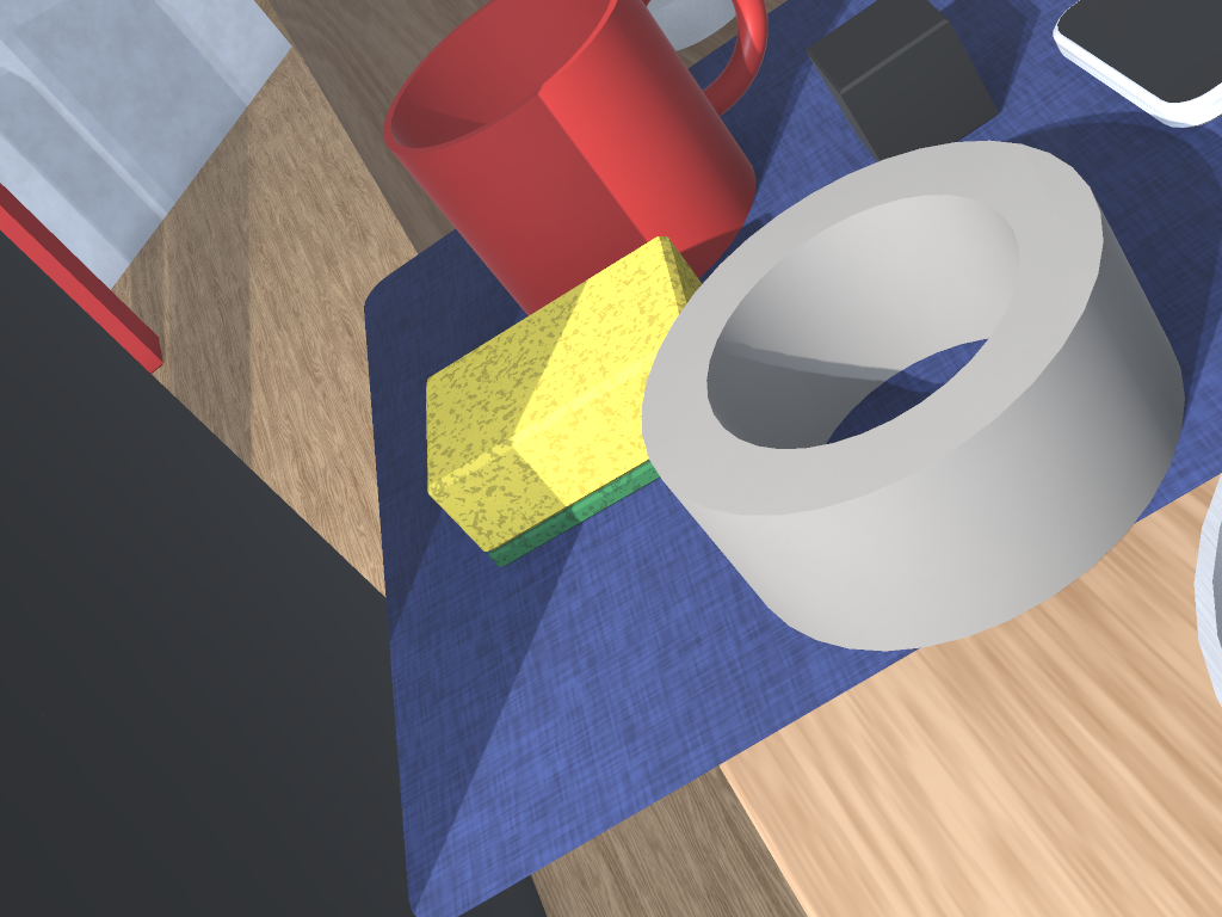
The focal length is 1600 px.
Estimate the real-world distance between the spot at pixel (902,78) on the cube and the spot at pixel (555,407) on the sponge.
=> They're about 13.7 cm apart.
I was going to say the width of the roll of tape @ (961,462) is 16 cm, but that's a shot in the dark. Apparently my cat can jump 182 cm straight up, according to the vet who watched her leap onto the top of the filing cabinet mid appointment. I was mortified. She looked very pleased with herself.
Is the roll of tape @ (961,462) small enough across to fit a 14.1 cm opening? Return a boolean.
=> true
